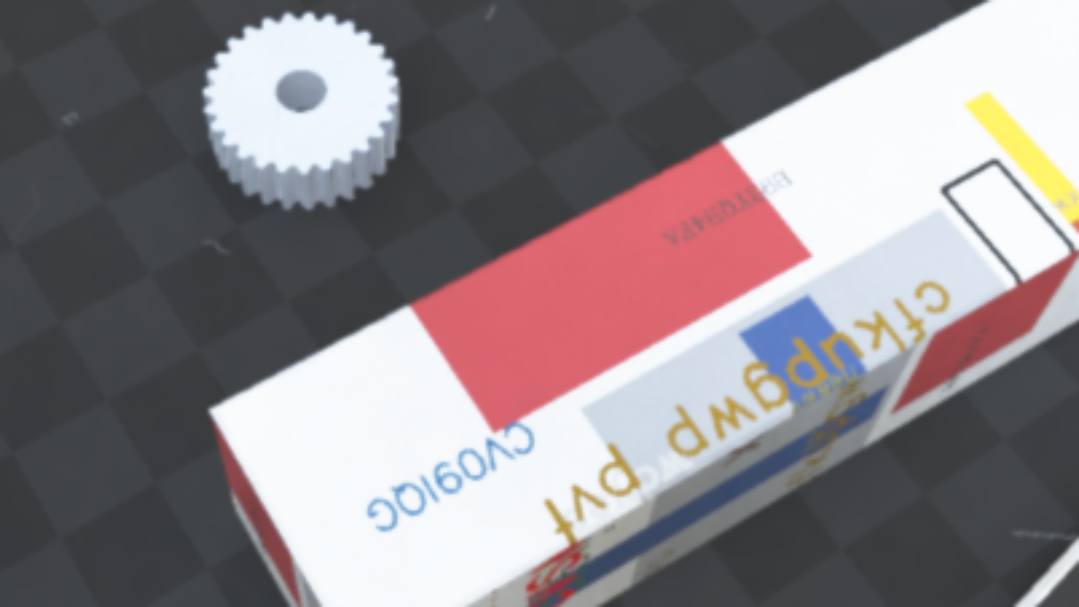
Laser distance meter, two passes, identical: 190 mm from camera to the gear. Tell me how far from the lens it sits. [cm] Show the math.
Distance from the camera = 19.0 cm (as stated)
No estimate is needed, so the answer is 19.0 cm.
